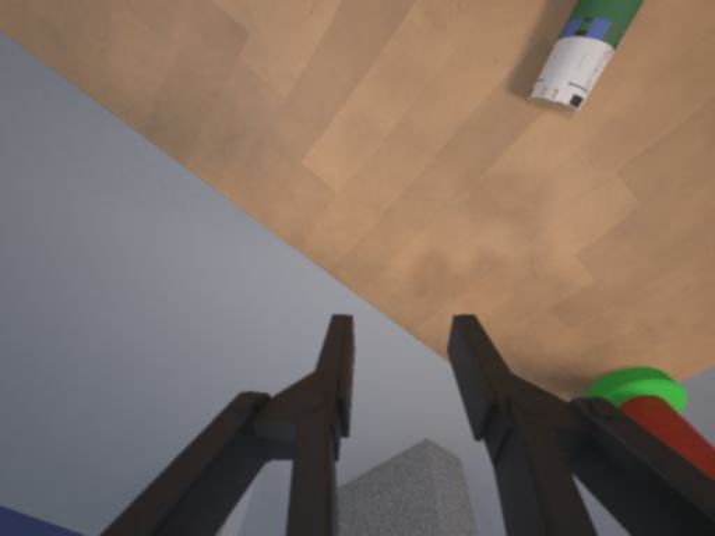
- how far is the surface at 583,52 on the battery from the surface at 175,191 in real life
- 1100mm
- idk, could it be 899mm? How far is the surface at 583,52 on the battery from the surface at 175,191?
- 1100mm
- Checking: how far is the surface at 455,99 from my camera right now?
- 206mm
